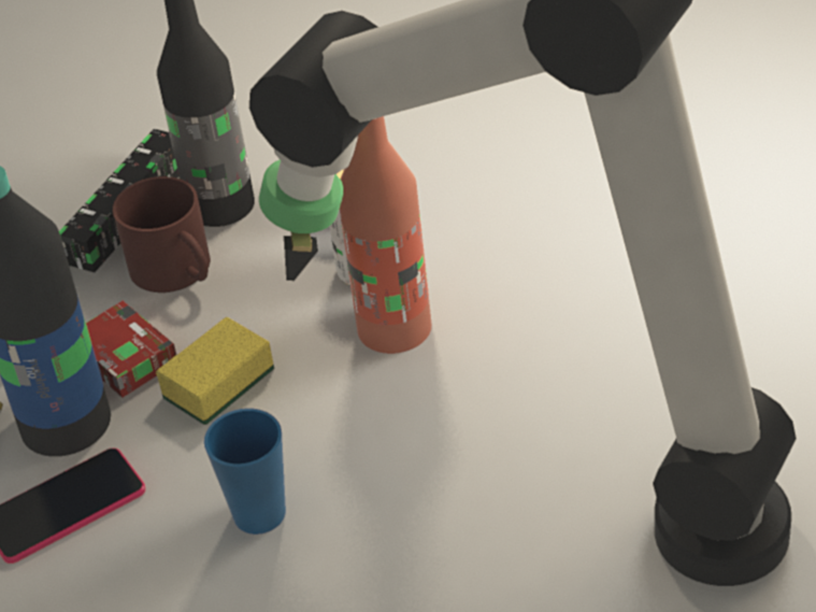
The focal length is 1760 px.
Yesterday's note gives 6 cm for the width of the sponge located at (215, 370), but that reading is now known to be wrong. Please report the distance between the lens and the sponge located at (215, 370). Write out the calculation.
Actual span ≈ 7.1 cm
Edge pixels: (193, 342), (238, 397)
Apparent span = sqrt((238 - 193)^2 + (397 - 342)^2) = 71 px
Depth = focal length * actual span / apparent span = 1760 * 7.1 / 71 = 176.0 cm
